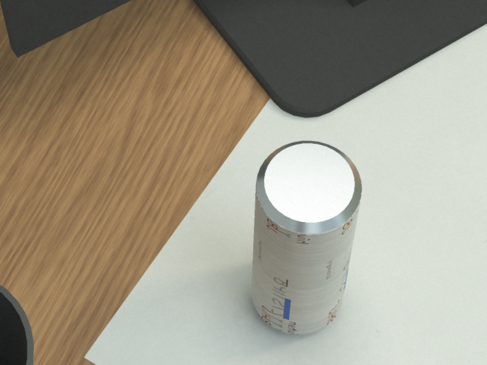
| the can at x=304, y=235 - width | 5.1 centimeters |
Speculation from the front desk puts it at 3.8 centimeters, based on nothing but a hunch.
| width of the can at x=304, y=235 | 5.1 centimeters |
